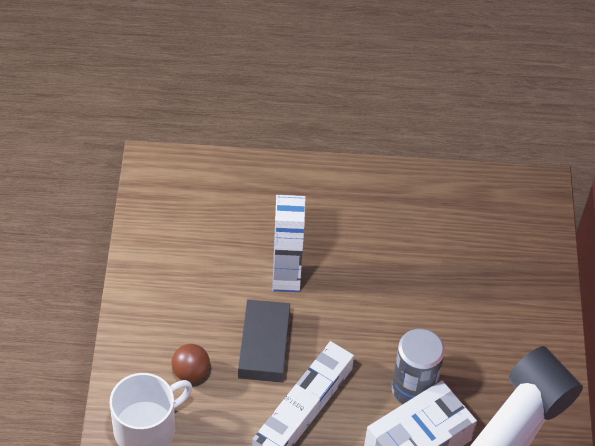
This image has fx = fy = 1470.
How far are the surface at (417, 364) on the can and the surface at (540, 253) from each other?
0.38 m.
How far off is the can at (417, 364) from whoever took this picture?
2.07 m.
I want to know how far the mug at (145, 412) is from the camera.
2.14 m.
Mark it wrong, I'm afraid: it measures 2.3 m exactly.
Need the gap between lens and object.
2.3 m.
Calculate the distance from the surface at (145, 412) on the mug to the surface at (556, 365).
0.71 m.
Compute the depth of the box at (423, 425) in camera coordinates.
2.24 m.
